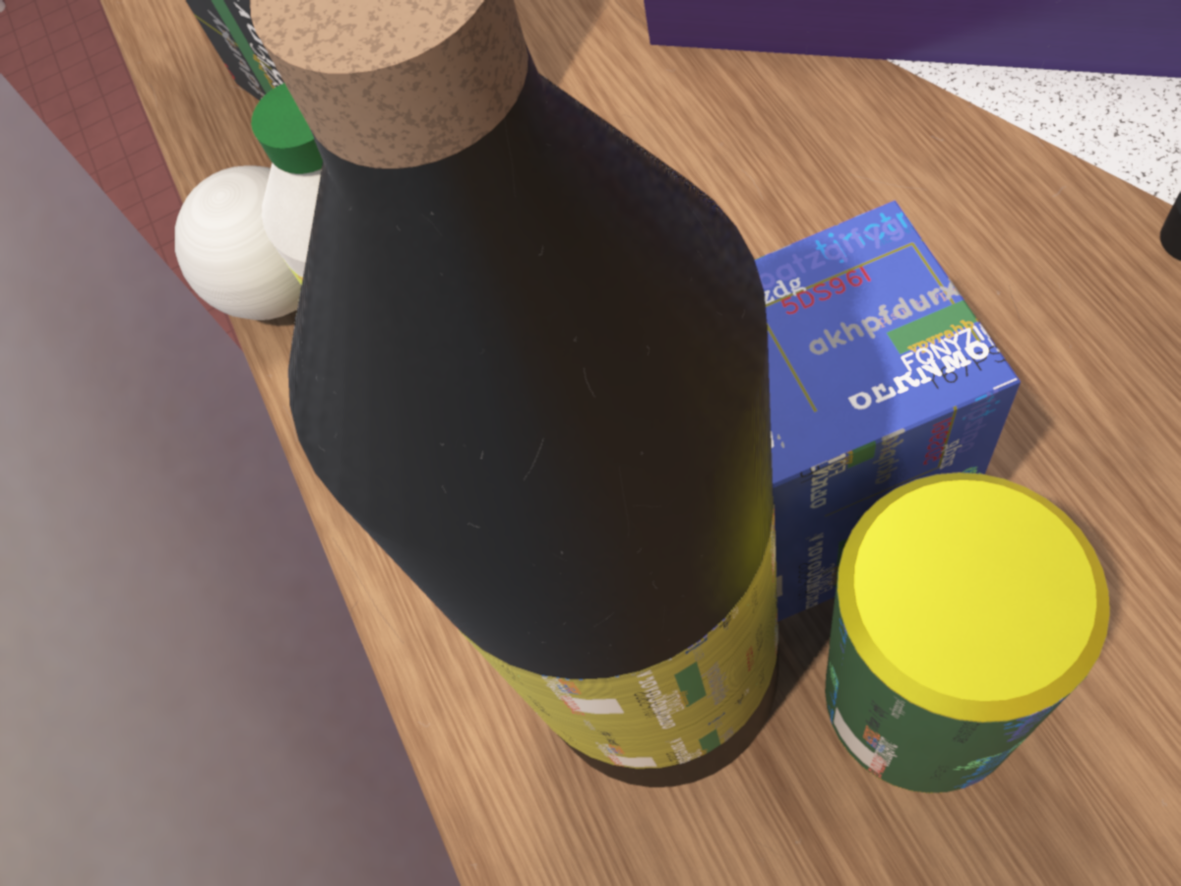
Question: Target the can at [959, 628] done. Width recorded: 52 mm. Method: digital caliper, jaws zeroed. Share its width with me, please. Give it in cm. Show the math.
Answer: Actual size ≈ 5.2 cm (from the question)
No estimate is needed, so the answer is 5.2 cm.
